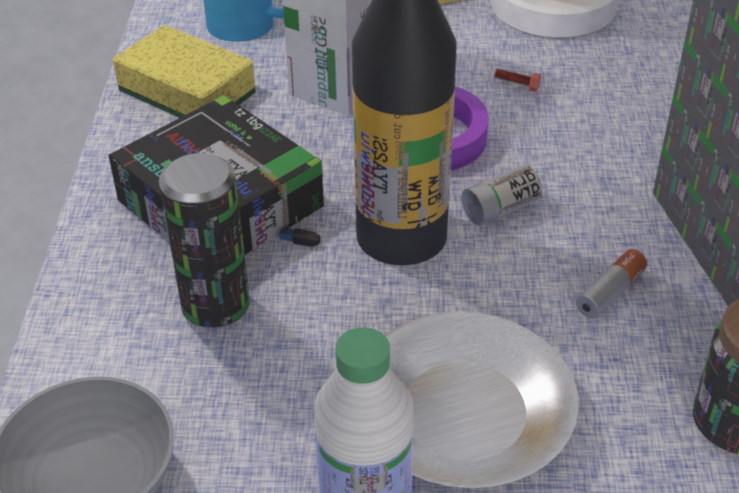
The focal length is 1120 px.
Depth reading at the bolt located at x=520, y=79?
42.5 inches

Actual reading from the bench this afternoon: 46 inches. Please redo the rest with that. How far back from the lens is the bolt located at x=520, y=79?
46 inches

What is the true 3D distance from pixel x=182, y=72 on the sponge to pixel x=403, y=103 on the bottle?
13.8 inches

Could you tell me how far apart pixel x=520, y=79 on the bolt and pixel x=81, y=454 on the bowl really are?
23.5 inches

